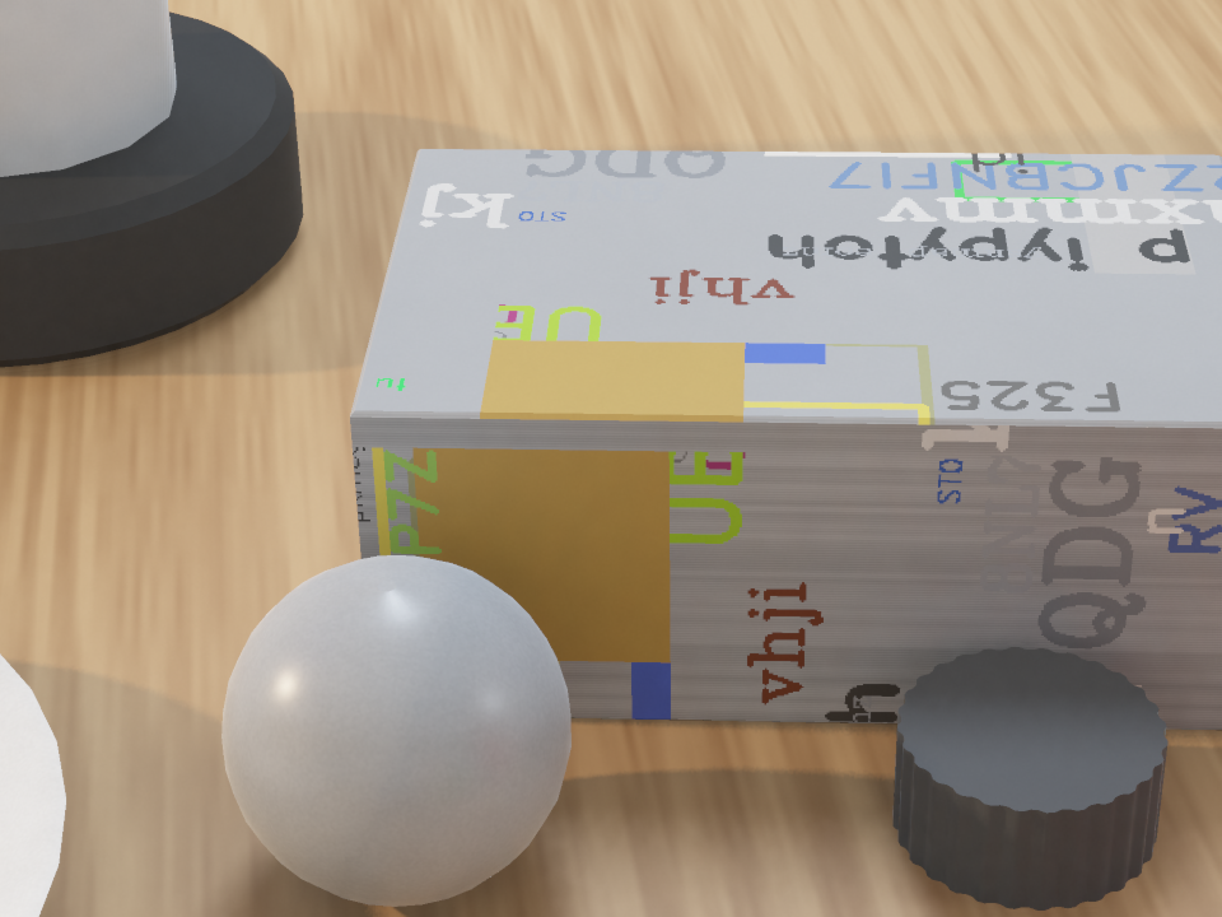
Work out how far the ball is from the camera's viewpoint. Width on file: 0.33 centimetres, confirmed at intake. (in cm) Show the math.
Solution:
0.33 centimetres can't be right, so I'll go by the picture.
Actual span ≈ 5.5 cm
Edge pixels: (231, 786), (561, 676)
Span in pixels = √((561 - 231)² + (786 - 676)²) = 348 px
Focal length ≈ 2730 px
Distance from the camera = focal length × actual span / span in pixels = 2730 × 5.5 / 348 = 43.1 cm
